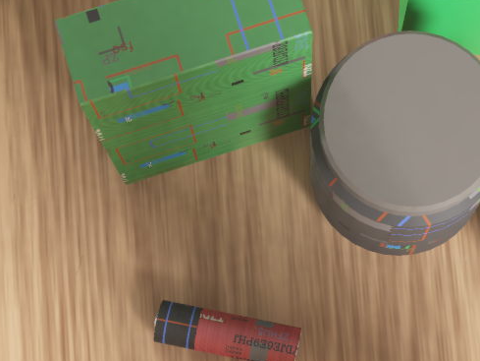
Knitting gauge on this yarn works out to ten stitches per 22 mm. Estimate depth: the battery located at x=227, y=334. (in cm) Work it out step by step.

True size ≈ 7.1 cm
Endpoints: (155, 320), (298, 349)
Size in the image = √((298 - 155)² + (349 - 320)²) = 146 px
Focal length ≈ 1630 px
Depth = focal length × true size / size in the image = 1630 × 7.1 / 146 = 79.3 cm
